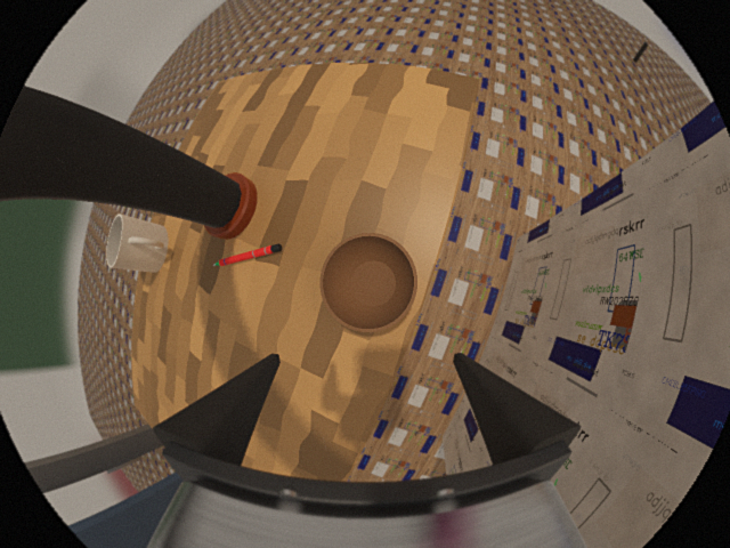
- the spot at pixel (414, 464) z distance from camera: 0.783m
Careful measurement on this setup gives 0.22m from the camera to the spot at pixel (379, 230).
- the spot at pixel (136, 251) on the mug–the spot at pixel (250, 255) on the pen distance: 0.204m
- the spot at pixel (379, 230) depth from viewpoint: 0.22m
